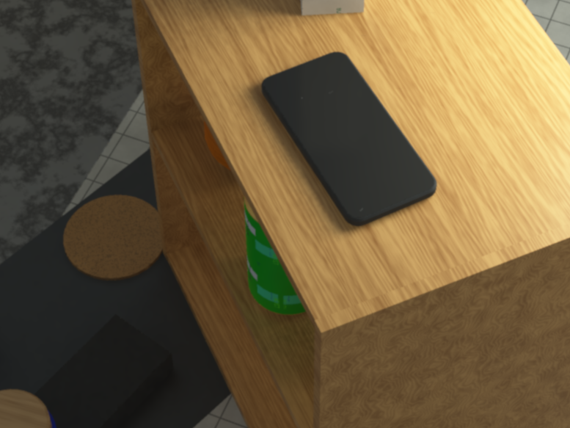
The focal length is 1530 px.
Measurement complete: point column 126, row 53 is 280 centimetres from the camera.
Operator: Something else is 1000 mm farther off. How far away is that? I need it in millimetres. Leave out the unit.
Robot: 3800
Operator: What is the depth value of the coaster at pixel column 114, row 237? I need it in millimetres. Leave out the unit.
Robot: 1474
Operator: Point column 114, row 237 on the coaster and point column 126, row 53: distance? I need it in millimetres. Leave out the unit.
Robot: 1369
